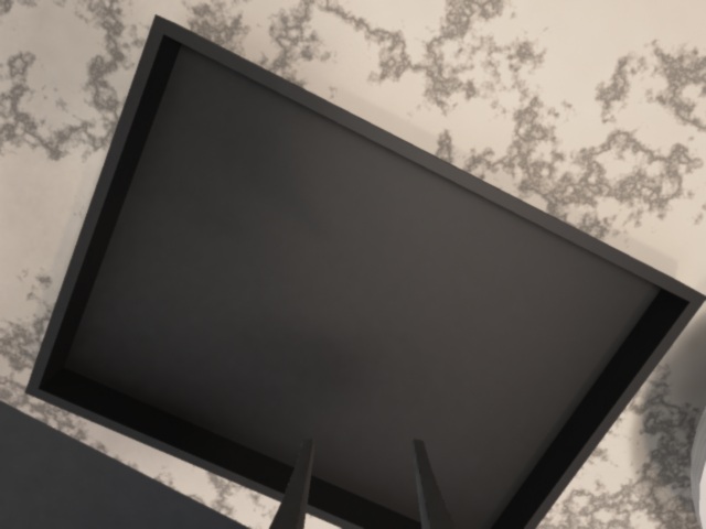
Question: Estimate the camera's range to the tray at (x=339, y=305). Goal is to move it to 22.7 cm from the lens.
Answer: 27.9 cm.

